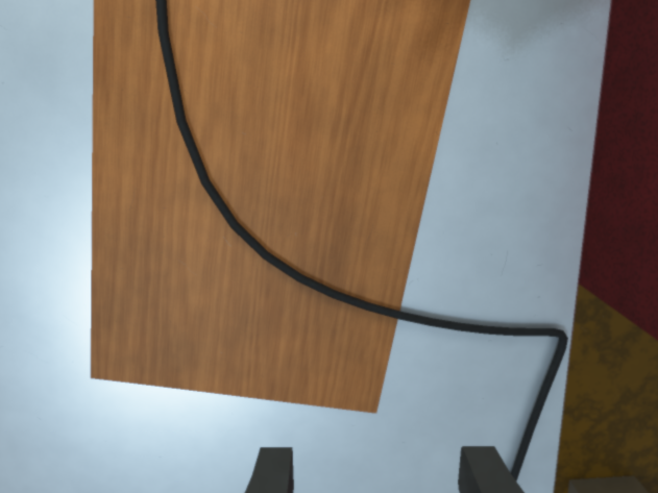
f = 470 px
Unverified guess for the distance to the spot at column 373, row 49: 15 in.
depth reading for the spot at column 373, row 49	11 in
